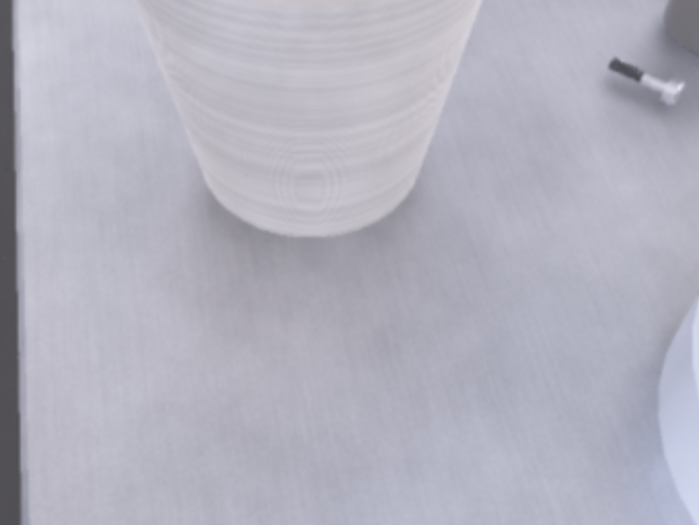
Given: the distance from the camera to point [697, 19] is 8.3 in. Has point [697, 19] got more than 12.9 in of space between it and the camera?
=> no
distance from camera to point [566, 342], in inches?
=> 6.7 in
